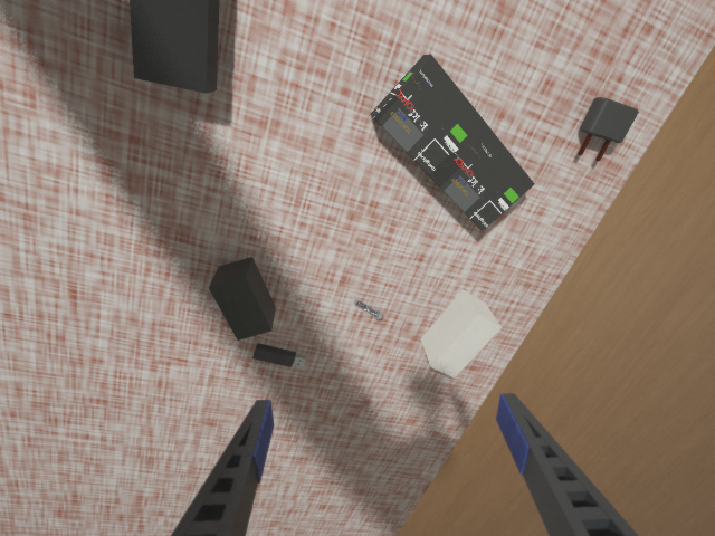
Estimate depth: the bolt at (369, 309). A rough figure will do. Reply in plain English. Roughly 38 centimetres.
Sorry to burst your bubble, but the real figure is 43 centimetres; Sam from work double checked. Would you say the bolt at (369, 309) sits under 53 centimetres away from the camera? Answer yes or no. Yes.
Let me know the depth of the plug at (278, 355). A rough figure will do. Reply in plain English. 45 centimetres from the camera.
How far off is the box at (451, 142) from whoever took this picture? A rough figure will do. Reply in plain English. The camera is 33 centimetres from the box at (451, 142).
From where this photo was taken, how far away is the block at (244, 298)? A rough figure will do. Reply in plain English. The camera is 37 centimetres from the block at (244, 298).
